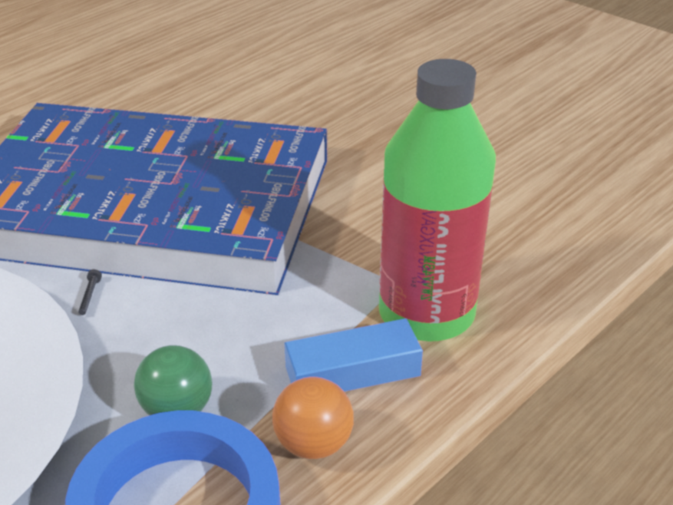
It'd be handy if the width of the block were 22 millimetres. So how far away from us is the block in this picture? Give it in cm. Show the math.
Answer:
True size ~ 3.3 cm
Edges: (348, 330), (359, 387)
Size in pixels = sqrt((359 - 348)**2 + (387 - 330)**2) = 58 px
Focal length ~ 910 px
Distance from the camera = focal length * true size / size in pixels = 910 * 3.3 / 58 = 51.8 cm
